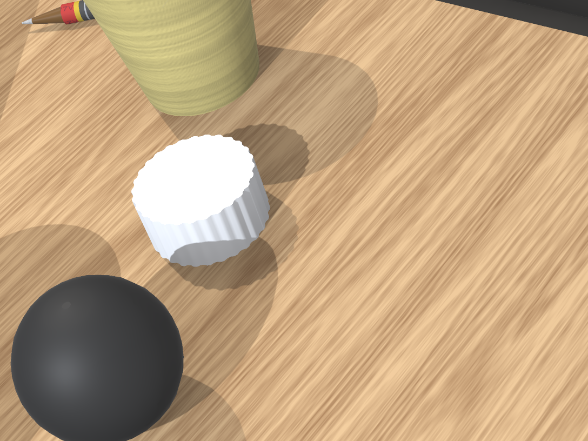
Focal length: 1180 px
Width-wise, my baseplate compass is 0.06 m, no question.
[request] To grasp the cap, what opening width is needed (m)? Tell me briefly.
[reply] The width of the cap is 0.048 m.
